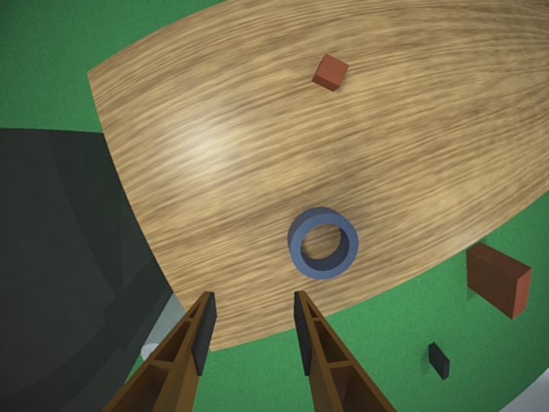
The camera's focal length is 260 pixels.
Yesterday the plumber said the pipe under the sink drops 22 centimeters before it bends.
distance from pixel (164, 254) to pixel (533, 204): 248.4 centimeters
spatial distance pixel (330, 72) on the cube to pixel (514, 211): 54.5 centimeters
